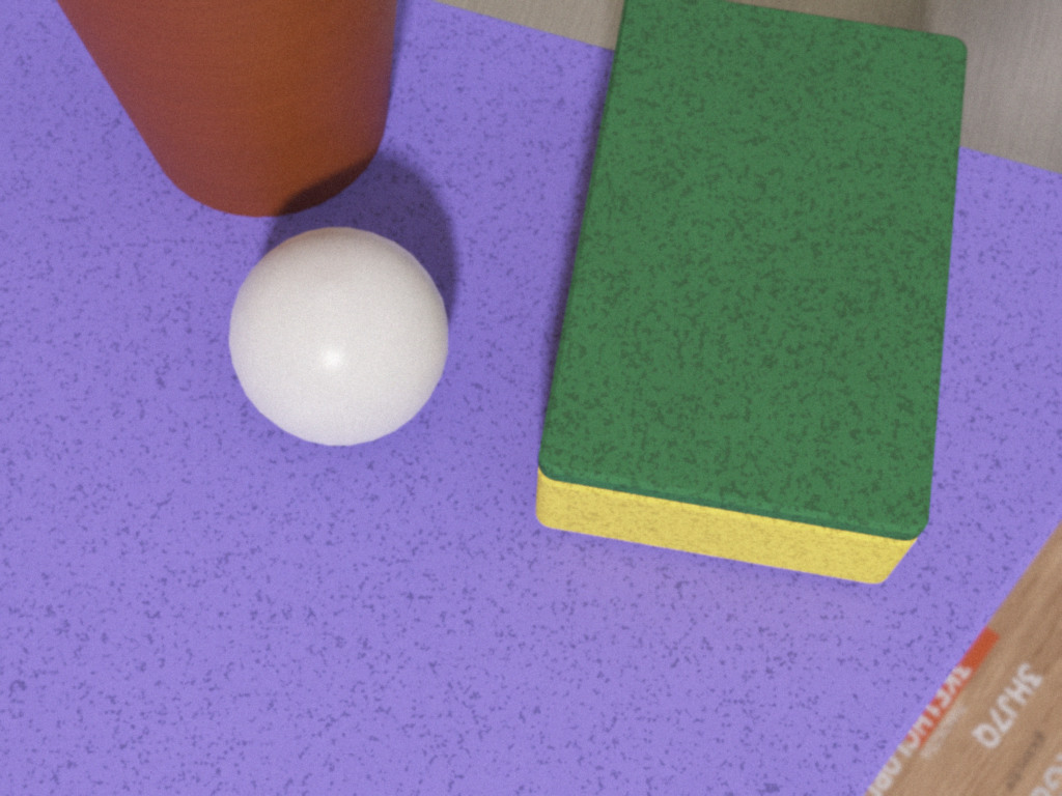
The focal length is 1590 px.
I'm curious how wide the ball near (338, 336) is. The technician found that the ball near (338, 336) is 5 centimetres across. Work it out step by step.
Physical span: about 5.0 cm (as stated)
Answer: 5.0 cm
